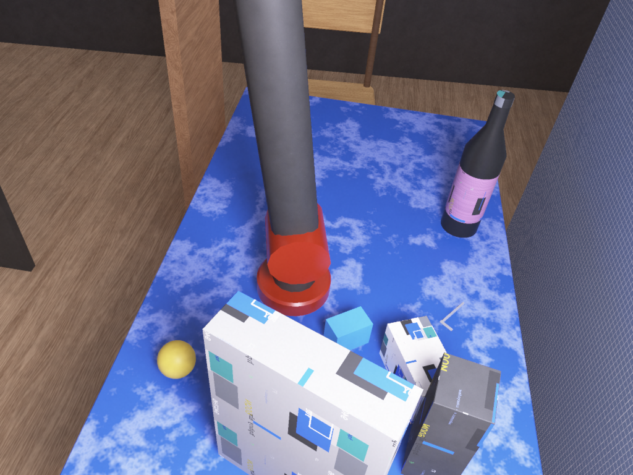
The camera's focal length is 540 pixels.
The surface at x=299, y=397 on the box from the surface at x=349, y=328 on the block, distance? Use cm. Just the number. 33.7
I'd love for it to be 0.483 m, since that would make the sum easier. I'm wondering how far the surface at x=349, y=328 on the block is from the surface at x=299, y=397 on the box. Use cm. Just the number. 33.7
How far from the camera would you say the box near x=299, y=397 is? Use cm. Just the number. 51.3
